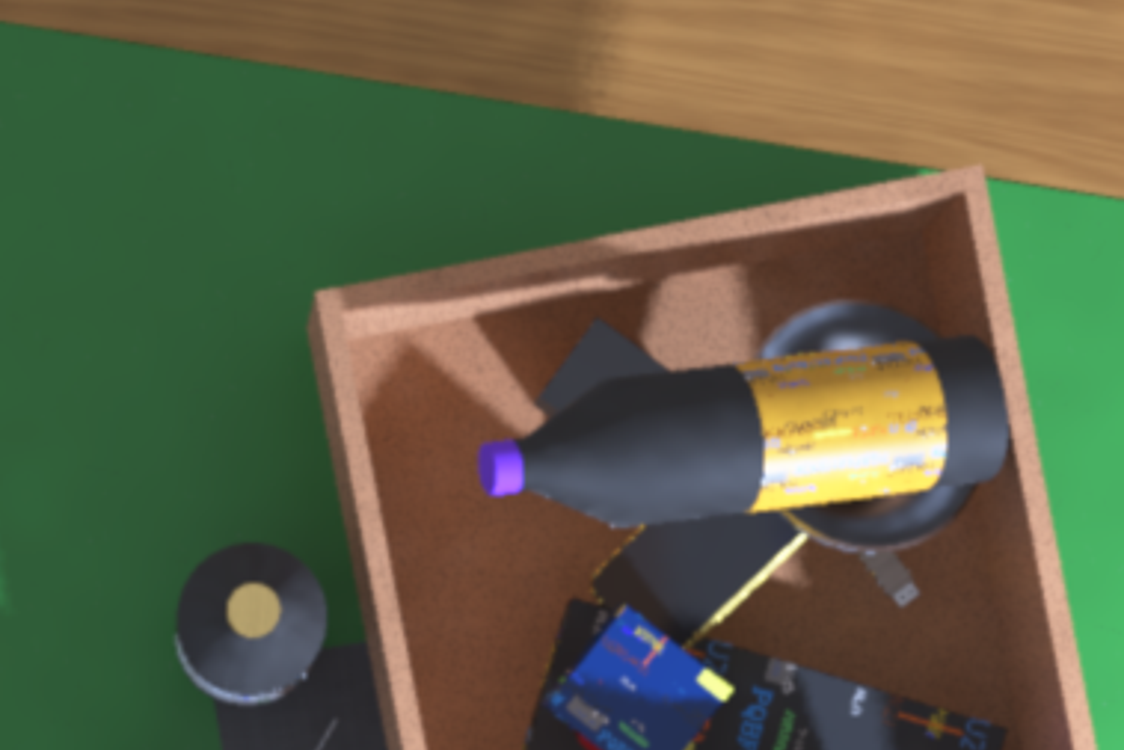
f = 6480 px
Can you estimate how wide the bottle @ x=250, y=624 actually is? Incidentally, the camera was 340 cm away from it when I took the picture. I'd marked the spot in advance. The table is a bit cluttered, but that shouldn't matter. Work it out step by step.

Distance from the camera ≈ 340.0 cm (your figure)
Edge pixels: (176, 624), (324, 624)
Size in the image = 324 - 176 = 148 px
Real size = distance from the camera × size in the image / focal length = 340.0 × 148 / 6480 = 7.8 cm
